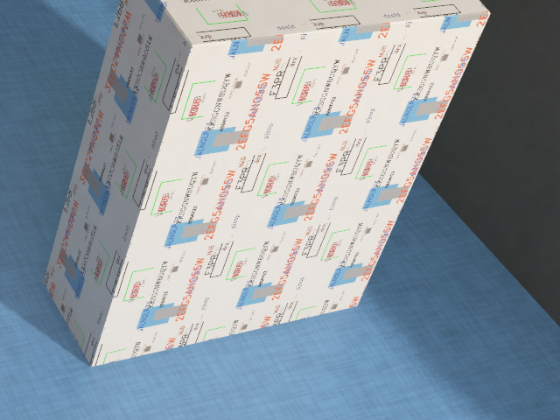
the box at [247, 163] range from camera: 0.749 meters
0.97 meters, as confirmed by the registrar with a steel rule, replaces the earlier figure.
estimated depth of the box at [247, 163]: 0.97 meters
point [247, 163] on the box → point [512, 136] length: 0.298 meters
